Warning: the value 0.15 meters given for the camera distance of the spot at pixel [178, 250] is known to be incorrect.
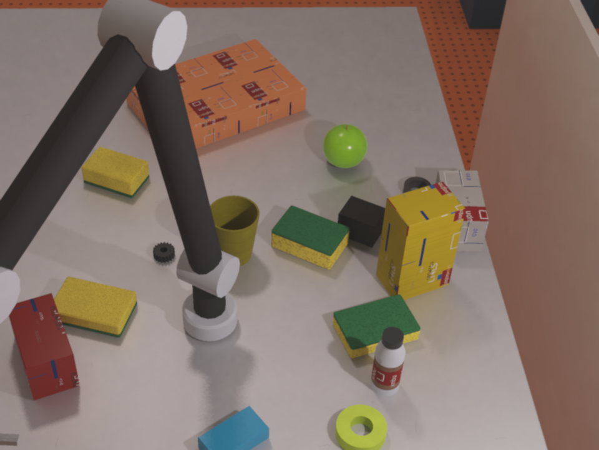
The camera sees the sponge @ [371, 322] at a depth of 1.44 meters.
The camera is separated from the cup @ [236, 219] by 1.56 meters.
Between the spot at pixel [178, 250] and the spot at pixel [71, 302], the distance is 0.21 meters.
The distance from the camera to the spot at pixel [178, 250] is 1.57 meters.
